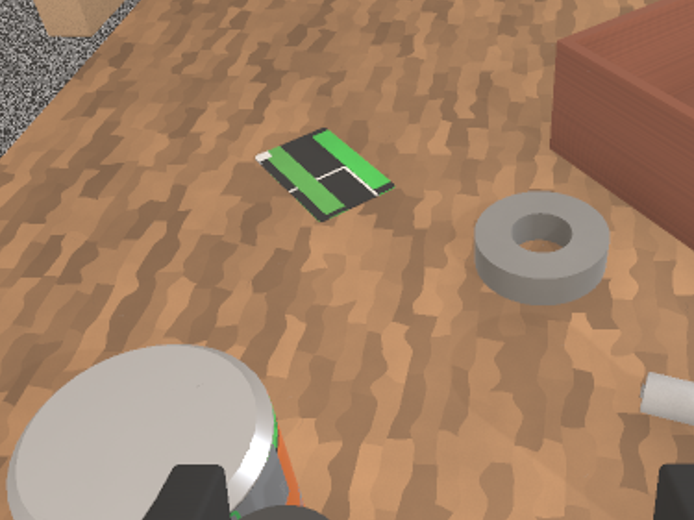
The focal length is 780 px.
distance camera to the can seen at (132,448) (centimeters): 22
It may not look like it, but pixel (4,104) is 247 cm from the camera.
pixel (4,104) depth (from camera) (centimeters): 247
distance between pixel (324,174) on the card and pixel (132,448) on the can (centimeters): 30
